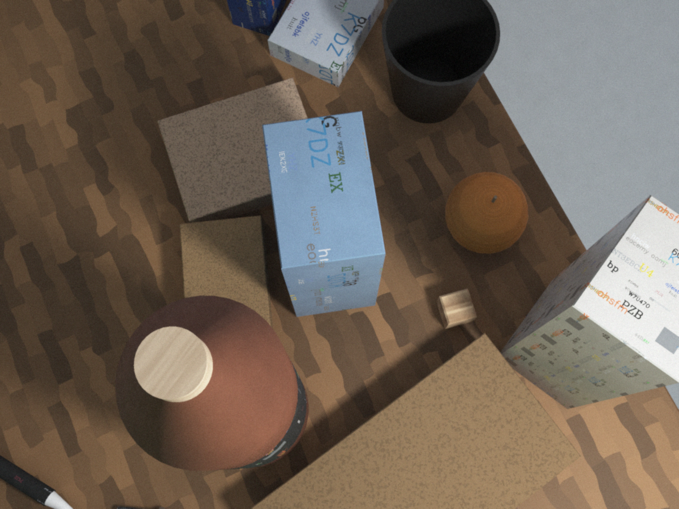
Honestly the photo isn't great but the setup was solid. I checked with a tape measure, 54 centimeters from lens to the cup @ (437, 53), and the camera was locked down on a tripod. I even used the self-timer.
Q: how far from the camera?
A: 54 centimeters
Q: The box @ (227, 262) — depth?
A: about 50 centimeters
